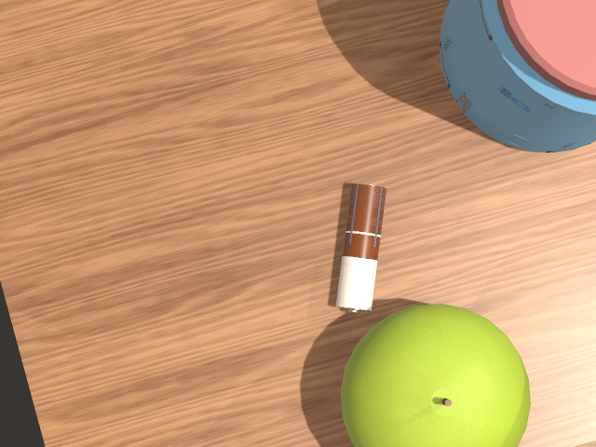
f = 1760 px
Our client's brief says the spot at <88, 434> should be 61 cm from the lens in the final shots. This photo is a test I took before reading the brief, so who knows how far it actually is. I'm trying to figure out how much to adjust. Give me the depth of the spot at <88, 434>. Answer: 70.6 cm
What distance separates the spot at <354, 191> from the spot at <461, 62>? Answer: 7.4 cm
